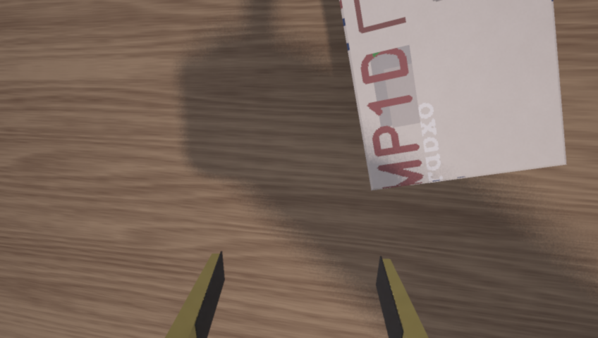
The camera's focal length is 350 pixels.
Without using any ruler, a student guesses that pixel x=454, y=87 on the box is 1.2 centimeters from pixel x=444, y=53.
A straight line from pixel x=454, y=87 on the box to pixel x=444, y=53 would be 1.1 centimeters long.
